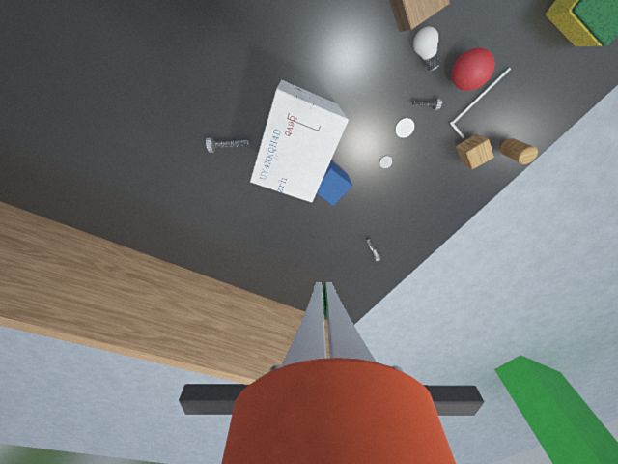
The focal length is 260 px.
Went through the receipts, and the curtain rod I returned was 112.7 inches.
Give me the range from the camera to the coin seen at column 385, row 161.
~15.2 inches.

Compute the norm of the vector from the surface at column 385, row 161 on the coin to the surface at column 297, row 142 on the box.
~6.6 inches.

